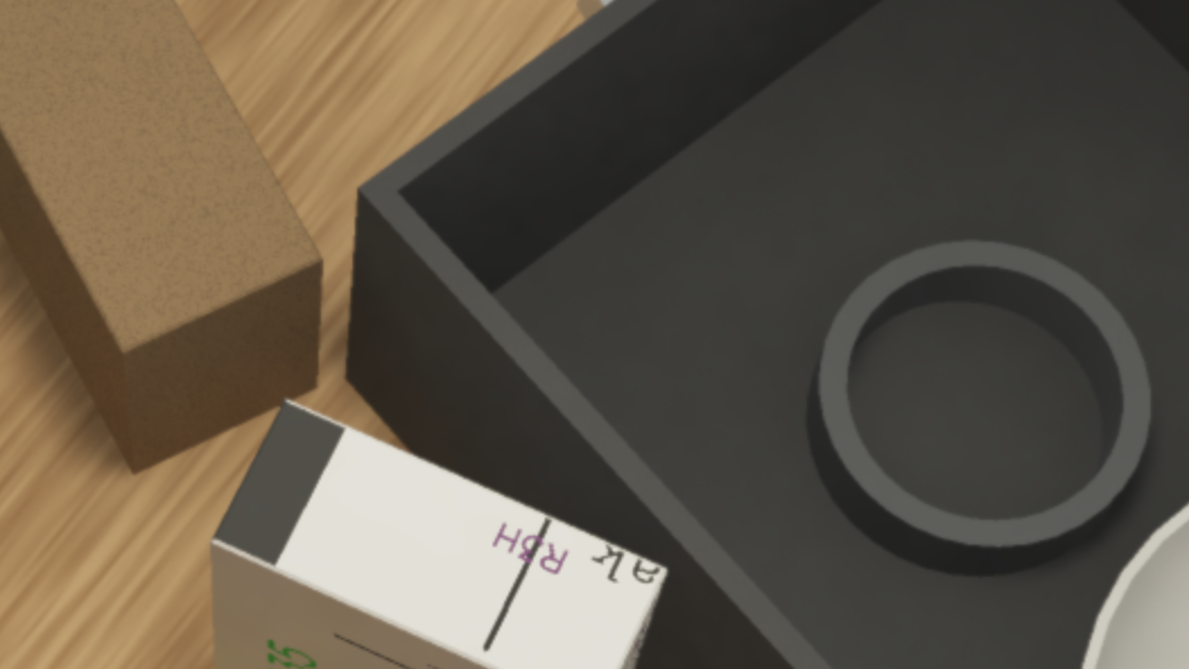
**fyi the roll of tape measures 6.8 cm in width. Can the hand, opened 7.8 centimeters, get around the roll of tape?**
Yes

